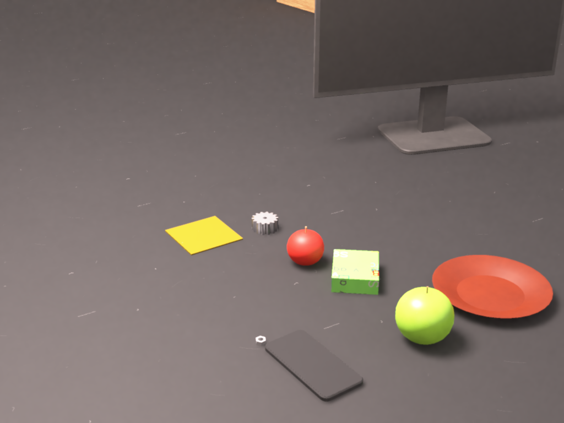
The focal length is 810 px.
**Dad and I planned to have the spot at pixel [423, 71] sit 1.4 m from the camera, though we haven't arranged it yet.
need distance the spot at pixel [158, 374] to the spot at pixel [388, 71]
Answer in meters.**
0.917 m

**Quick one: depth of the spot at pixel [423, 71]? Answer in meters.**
1.753 m

